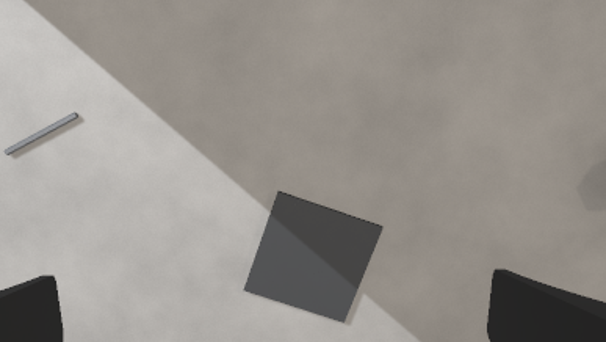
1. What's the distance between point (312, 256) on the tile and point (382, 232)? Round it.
approximately 4 centimetres
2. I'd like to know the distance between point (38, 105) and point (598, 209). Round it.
approximately 31 centimetres
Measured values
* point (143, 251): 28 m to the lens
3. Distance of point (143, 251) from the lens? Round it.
28 m can't be right. It looks like about 28 centimetres.
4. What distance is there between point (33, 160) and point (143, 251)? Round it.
approximately 8 centimetres
